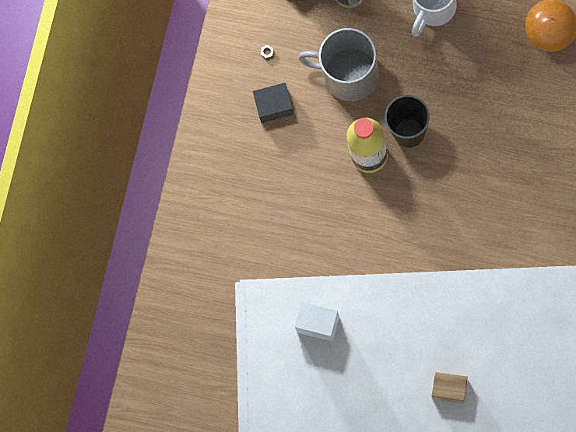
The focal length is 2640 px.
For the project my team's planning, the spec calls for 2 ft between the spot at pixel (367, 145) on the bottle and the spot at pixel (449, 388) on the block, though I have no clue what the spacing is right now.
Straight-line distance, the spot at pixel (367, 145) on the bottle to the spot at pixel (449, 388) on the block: 1.5 ft.
